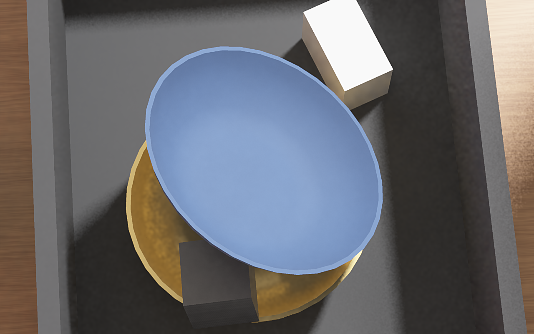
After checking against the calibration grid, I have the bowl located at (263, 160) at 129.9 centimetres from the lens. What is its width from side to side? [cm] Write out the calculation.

Distance from the camera ≈ 129.9 cm (given)
Edge pixels: (161, 75), (364, 246)
Size in pixels = √((364 - 161)² + (246 - 75)²) = 265 px
Focal length ≈ 1670 px
Actual size = distance from the camera · size in pixels / focal length = 129.9 · 265 / 1670 = 20.6 cm
